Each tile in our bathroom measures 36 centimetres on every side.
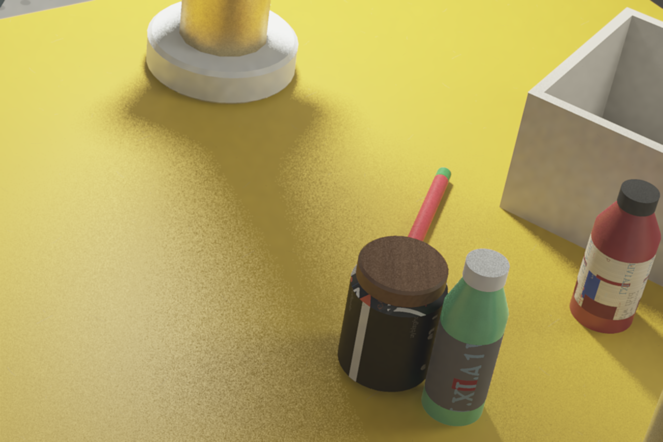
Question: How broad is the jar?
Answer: roughly 6.7 centimetres

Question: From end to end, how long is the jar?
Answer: roughly 11.4 centimetres

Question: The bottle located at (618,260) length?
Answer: roughly 13 centimetres

